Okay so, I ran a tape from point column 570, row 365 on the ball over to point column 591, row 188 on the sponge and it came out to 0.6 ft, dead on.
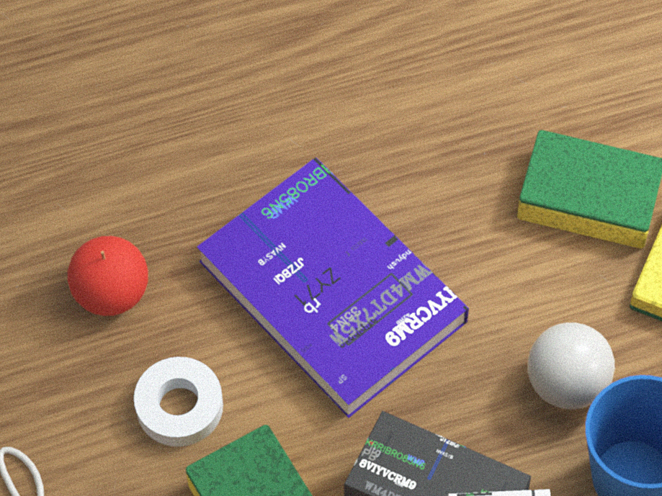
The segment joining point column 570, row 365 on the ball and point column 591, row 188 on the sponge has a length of 0.6 ft.
